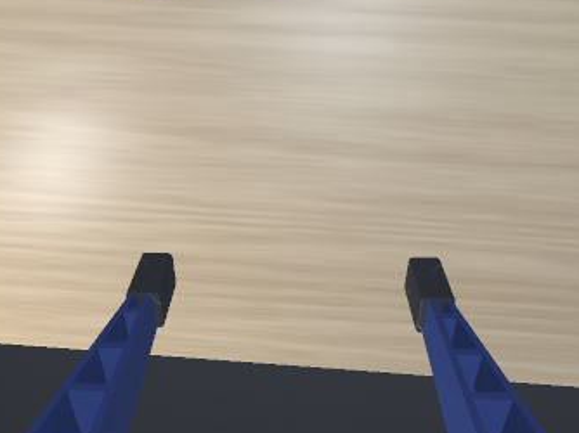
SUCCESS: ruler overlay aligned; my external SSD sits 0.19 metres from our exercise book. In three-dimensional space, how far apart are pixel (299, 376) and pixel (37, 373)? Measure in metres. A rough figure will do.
Roughly 0.83 metres.
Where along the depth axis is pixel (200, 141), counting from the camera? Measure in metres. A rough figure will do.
Roughly 0.35 metres.
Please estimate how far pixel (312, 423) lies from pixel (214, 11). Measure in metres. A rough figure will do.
Roughly 1.62 metres.
